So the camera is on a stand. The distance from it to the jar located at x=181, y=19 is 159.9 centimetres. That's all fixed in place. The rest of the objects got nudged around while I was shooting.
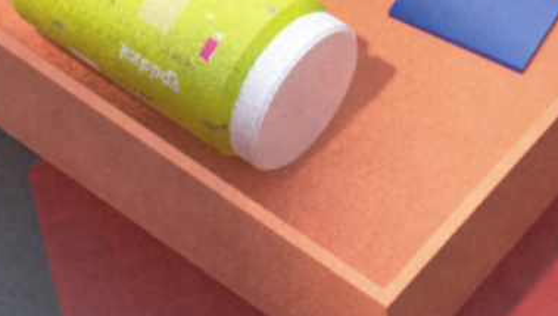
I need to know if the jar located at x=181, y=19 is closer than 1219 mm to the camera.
no
